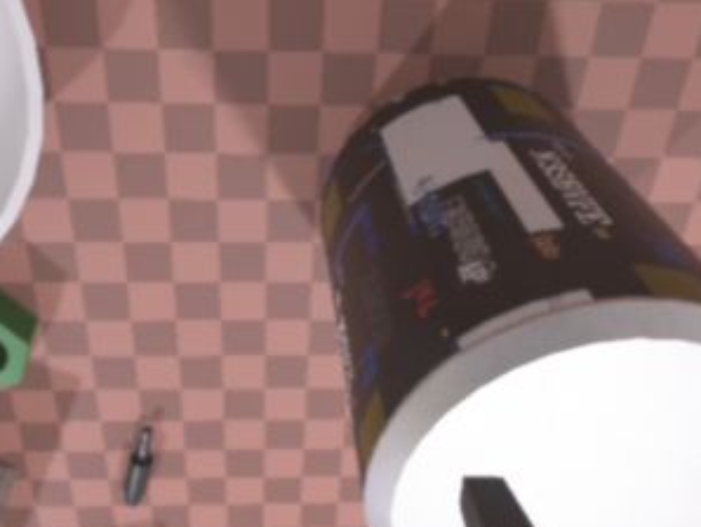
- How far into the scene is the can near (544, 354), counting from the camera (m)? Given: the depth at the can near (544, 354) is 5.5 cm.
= 0.055
